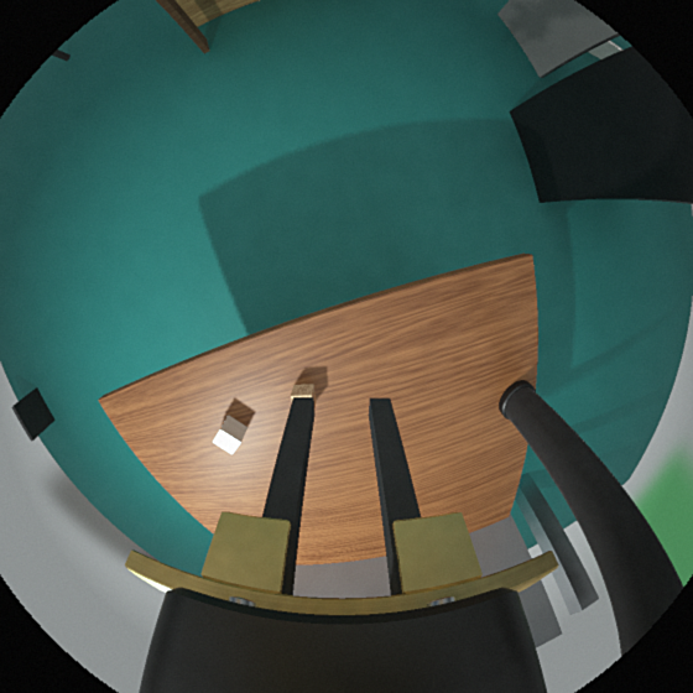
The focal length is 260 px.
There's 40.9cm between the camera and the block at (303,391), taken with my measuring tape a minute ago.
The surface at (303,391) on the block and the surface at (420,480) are 37cm apart.
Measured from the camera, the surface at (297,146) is 80cm away.
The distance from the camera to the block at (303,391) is 40.9cm.
